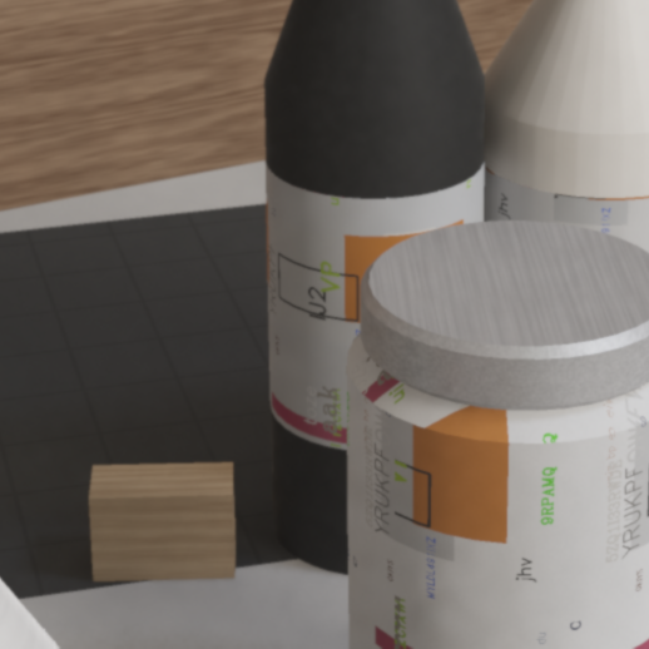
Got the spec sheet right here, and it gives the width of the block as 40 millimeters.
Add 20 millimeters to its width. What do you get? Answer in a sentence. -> Going by the figure you gave, it's 60 millimeters.
